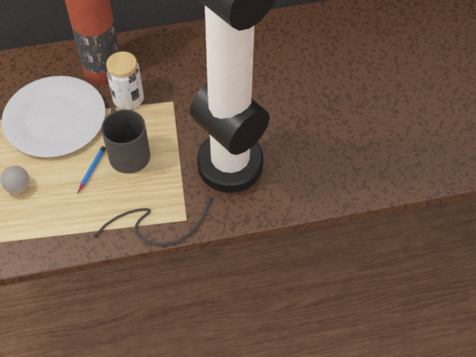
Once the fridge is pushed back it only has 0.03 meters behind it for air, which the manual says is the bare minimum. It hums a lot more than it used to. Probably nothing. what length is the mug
Roughly 0.13 meters.
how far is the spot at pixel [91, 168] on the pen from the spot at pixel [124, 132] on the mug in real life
It comes to 0.1 meters.
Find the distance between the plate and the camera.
1.62 meters.
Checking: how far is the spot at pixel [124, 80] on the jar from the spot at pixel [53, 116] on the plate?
approx 0.19 meters
